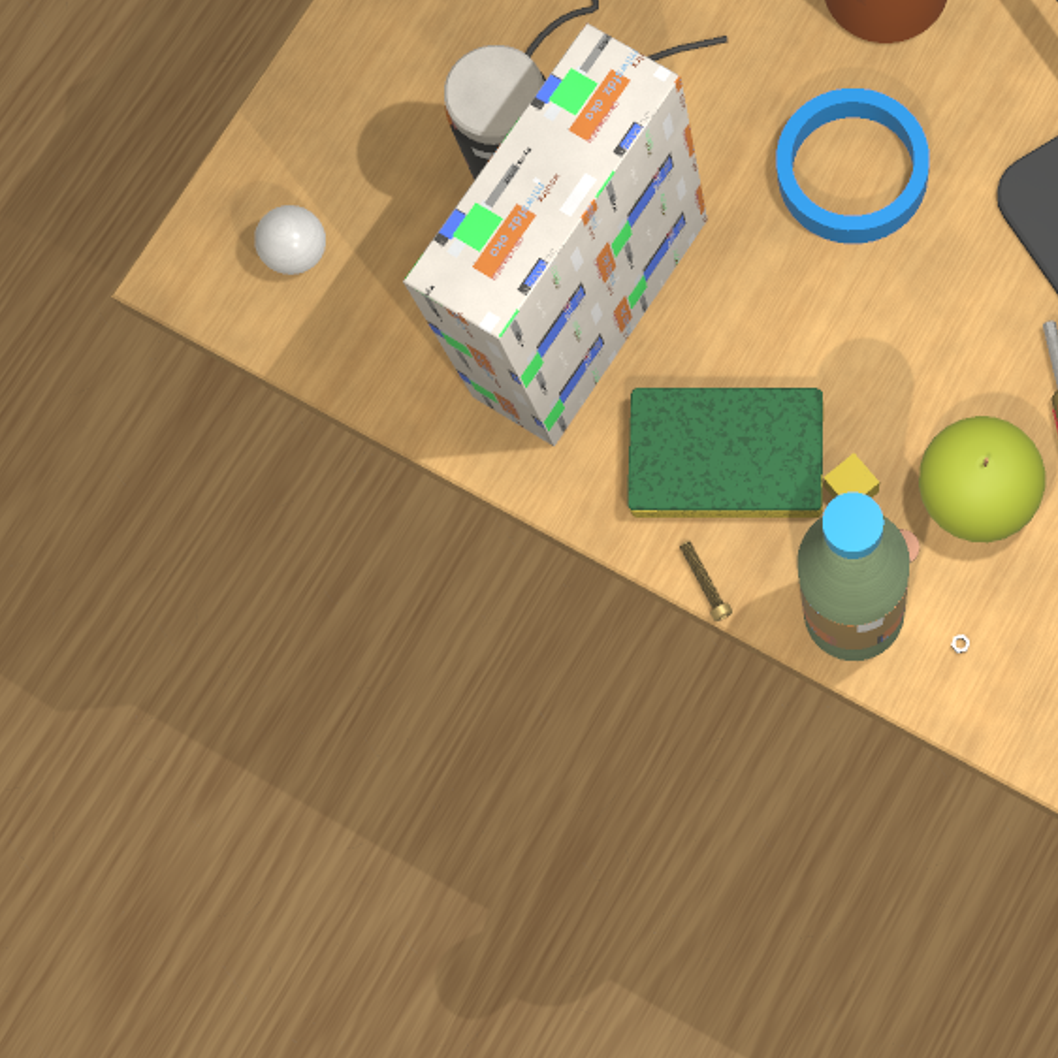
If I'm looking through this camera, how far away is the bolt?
1.28 metres.

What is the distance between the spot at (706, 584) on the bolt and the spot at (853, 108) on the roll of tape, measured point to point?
0.31 metres.

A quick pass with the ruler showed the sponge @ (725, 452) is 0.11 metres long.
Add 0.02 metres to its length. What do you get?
0.13 metres.

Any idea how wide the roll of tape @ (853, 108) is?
0.09 metres.

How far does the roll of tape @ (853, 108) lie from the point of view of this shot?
1.31 metres.

